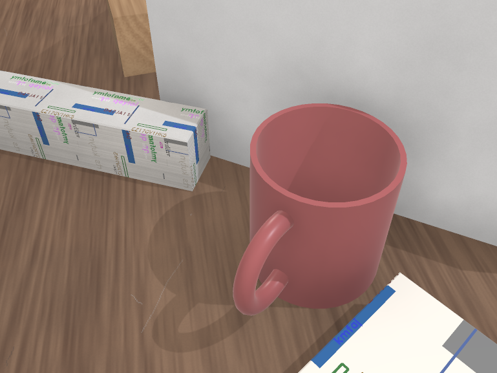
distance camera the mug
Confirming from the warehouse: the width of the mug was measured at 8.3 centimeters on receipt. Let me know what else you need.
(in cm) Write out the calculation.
Actual size = 8.3 cm (your figure)
Edges: (250, 204), (390, 221)
Apparent size = sqrt((390 - 250)^2 + (221 - 204)^2) = 141 px
Focal length ≈ 510 px
Distance from the camera = focal length * actual size / apparent size = 510 * 8.3 / 141 = 30.0 cm
